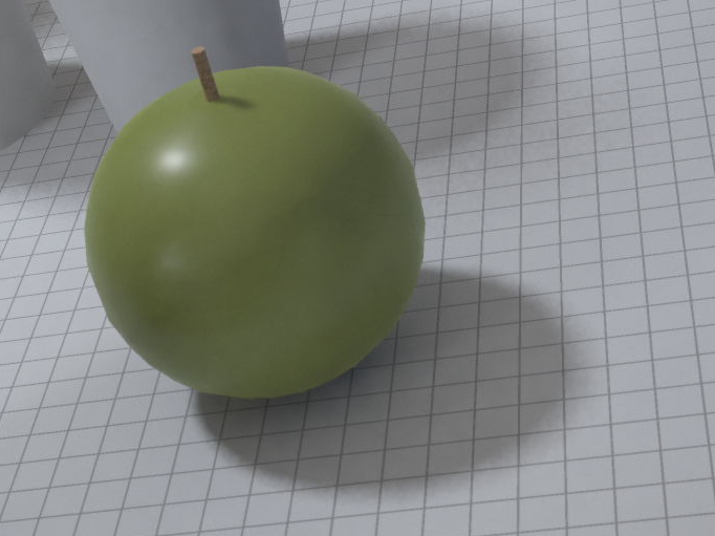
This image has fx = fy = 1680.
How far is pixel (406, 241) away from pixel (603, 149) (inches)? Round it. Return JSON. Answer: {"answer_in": 3}
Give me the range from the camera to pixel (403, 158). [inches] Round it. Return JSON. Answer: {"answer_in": 12}
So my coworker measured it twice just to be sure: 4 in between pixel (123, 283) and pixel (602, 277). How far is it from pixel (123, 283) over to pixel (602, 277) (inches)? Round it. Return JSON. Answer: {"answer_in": 4}
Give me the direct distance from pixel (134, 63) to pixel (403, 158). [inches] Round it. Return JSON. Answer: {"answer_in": 5}
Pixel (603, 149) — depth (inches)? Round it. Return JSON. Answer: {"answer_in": 15}
